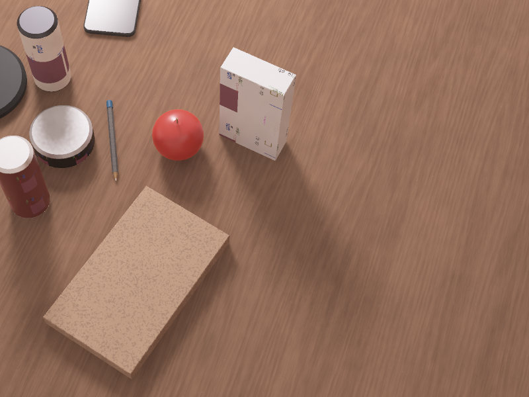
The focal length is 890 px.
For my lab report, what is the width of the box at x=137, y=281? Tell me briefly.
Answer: Just about 0.136 meters.
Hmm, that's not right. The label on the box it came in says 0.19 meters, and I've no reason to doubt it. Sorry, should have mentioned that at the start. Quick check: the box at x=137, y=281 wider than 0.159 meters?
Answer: yes
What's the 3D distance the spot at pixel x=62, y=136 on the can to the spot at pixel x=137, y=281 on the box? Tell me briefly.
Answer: 0.325 meters
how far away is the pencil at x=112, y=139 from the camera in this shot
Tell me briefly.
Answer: Depth: 1.729 meters.
